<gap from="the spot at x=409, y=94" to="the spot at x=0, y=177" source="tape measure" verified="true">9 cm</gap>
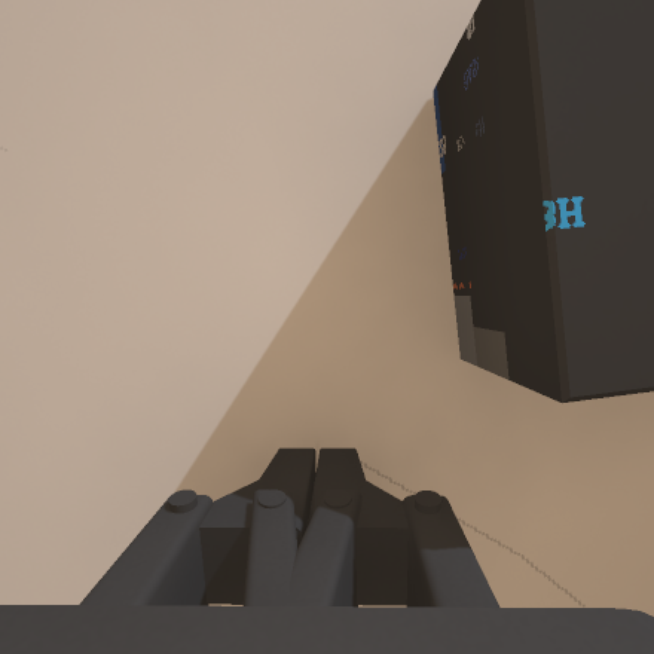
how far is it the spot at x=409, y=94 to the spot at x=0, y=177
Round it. 9 cm
